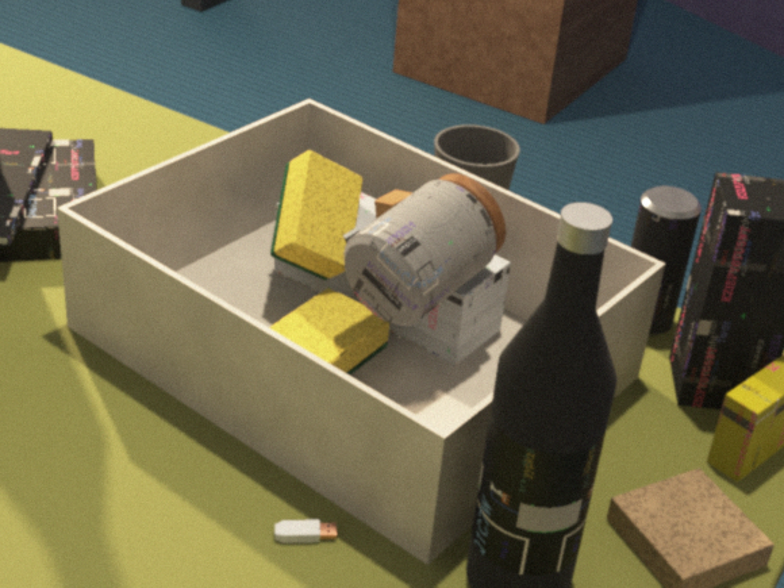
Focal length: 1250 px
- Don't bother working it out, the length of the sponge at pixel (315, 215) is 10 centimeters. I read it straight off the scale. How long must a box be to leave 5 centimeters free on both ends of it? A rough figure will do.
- 20 centimeters
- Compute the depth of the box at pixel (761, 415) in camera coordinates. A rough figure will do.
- ~95 centimeters
